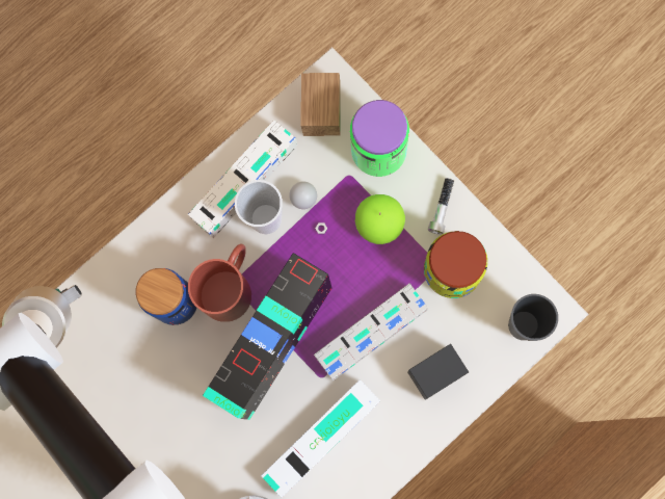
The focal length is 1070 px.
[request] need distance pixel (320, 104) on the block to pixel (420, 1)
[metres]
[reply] 1.13 m
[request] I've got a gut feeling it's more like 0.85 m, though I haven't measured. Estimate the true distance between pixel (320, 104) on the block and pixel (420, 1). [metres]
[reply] 1.13 m
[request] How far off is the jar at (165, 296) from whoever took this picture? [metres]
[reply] 1.5 m
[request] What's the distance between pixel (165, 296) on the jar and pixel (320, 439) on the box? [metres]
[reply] 0.31 m
